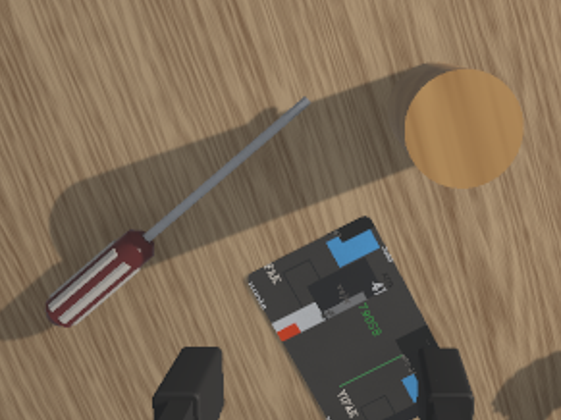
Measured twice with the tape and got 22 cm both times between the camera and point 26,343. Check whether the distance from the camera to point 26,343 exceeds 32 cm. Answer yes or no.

no

